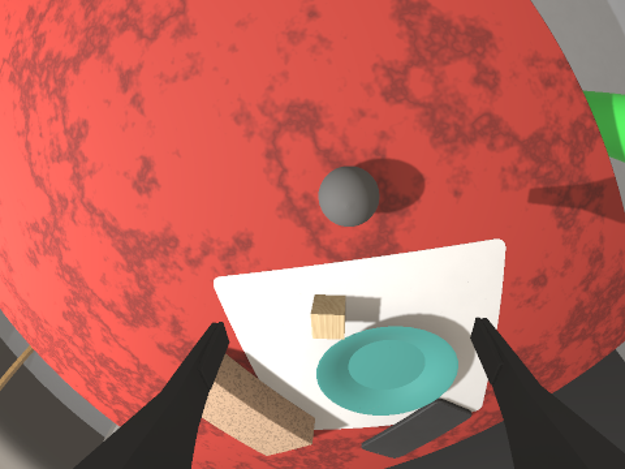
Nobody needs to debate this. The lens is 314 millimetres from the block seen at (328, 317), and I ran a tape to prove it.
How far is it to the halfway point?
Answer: 157 millimetres.
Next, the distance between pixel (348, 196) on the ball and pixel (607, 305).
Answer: ~426 millimetres.
